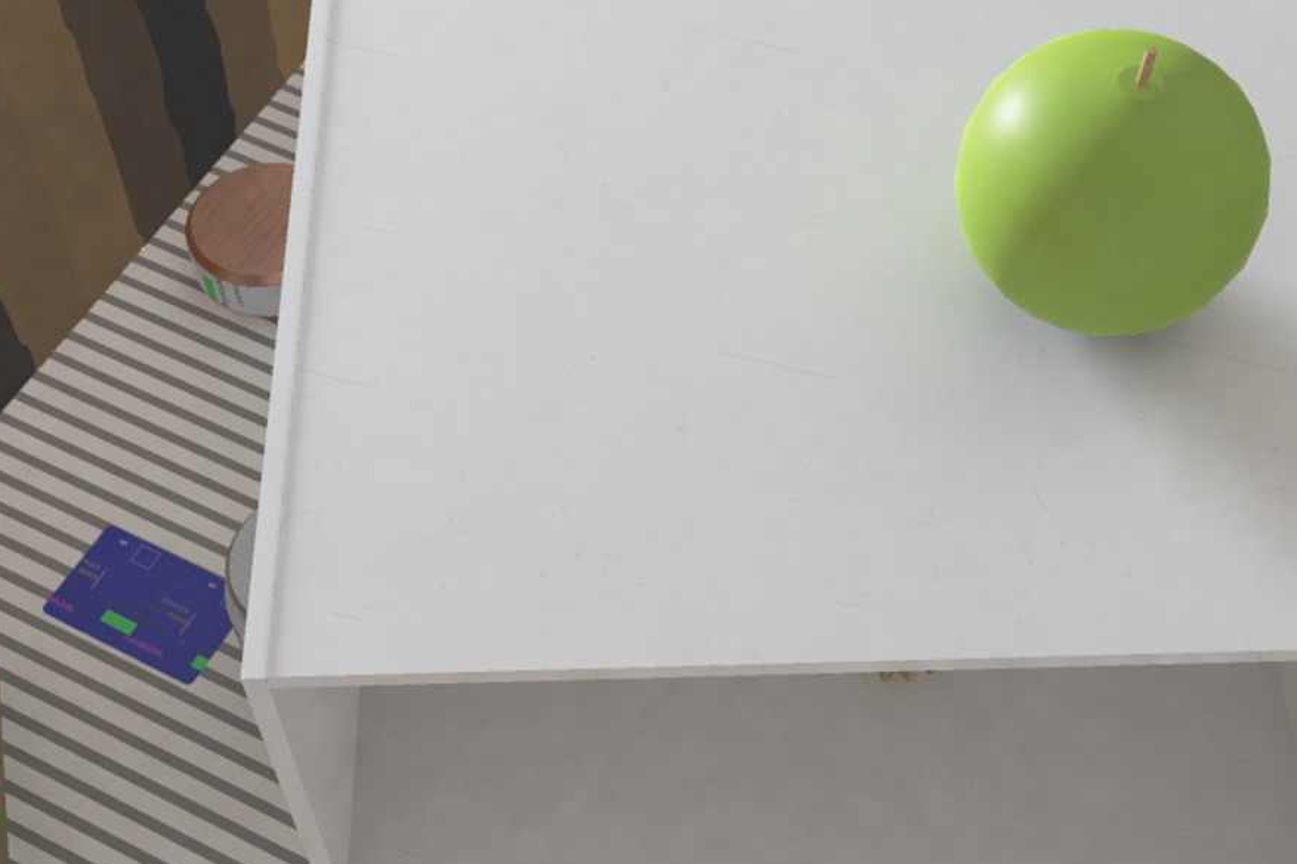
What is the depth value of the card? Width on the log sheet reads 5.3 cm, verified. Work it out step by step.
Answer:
Real span: about 5.3 cm (as stated)
Endpoints: (120, 651), (169, 553)
Span in the image = sqrt((169 - 120)^2 + (651 - 553)^2) = 110 px
Focal length: about 1880 px
Distance from the camera = focal length * real span / span in the image = 1880 * 5.3 / 110 = 90.6 cm
